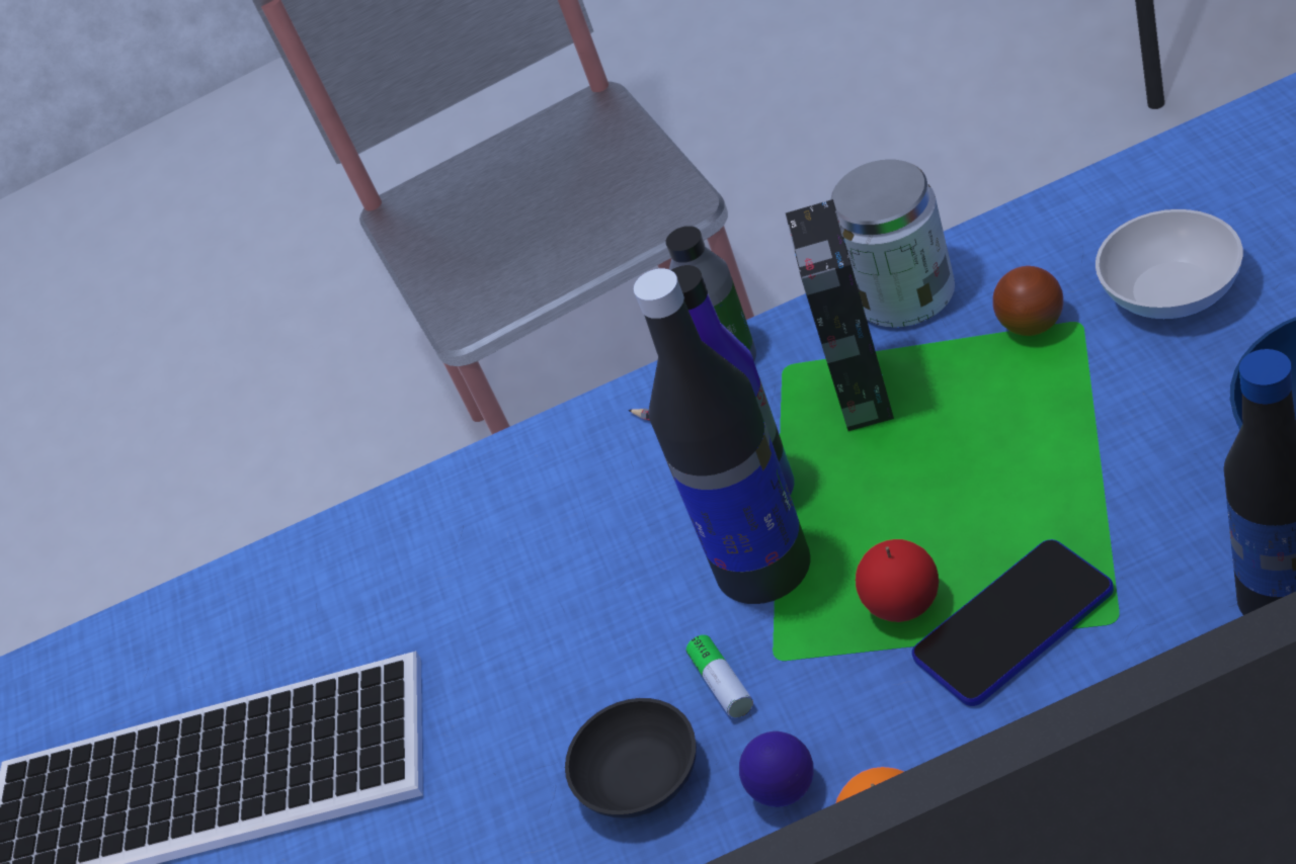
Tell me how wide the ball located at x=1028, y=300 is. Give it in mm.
roughly 55 mm
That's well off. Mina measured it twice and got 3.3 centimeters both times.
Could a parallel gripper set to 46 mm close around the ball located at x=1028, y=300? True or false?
true
